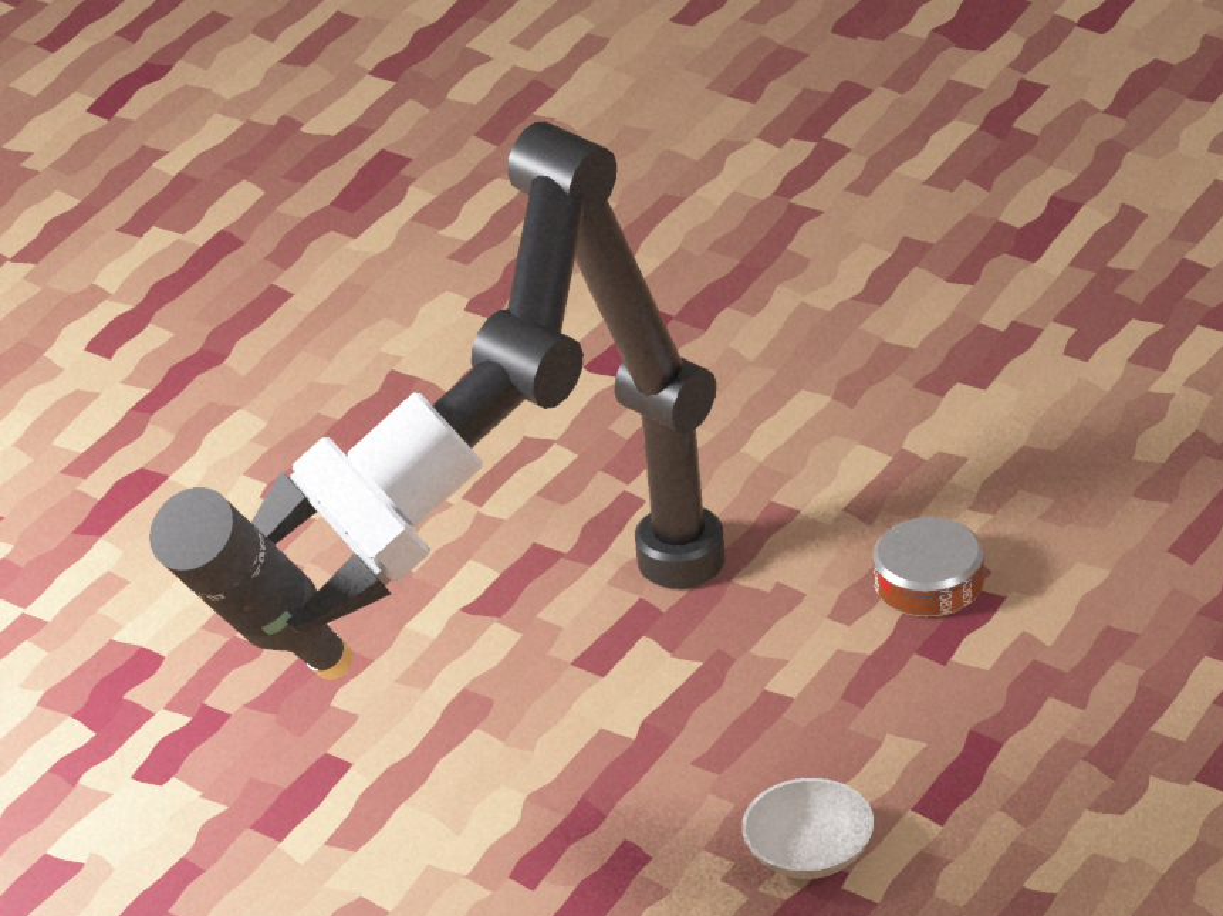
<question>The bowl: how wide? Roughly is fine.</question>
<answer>In reality, the bowl is 0.1 m wide.</answer>
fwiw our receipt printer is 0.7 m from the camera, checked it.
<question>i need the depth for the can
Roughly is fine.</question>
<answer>Along the camera's viewing axis, the can is 3.3 m out.</answer>
